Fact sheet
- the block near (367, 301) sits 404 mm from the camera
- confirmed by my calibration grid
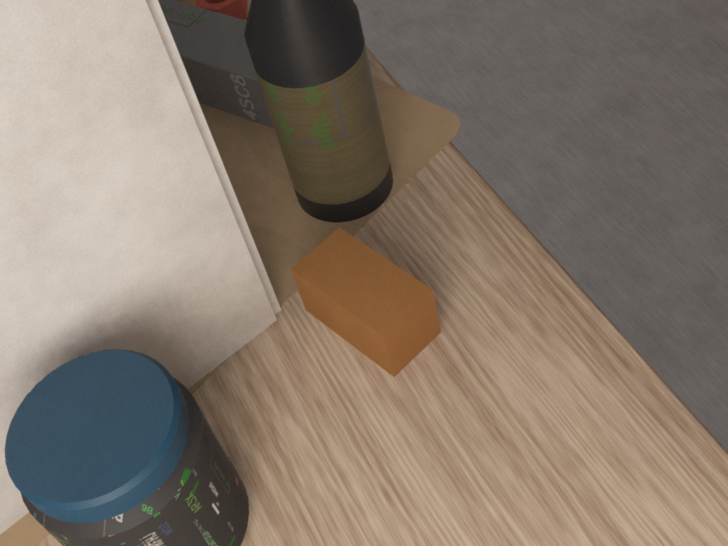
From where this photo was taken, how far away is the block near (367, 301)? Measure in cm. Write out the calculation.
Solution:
Distance ≈ 40.4 cm, as given
Answer: 40.4 cm
